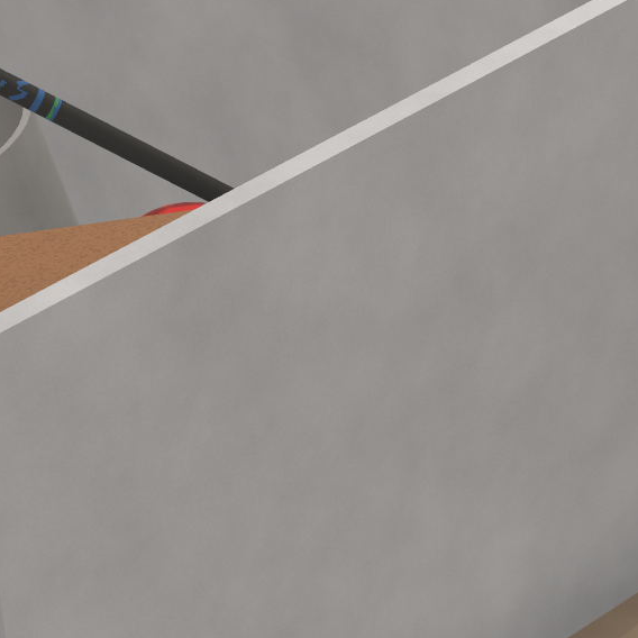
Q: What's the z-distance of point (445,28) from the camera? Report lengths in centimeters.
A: 152 cm
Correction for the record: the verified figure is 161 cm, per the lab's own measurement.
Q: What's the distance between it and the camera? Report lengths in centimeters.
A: 161 cm
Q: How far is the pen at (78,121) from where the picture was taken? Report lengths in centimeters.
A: 159 cm
